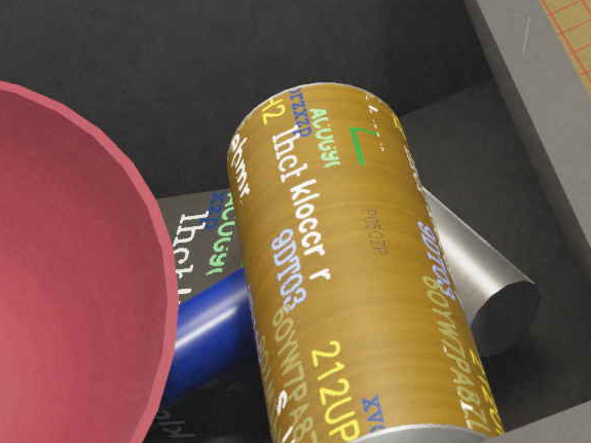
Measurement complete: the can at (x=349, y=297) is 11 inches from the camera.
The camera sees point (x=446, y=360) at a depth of 10.6 inches.
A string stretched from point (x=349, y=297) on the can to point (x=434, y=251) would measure 1.3 inches.
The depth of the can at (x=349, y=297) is 11 inches.
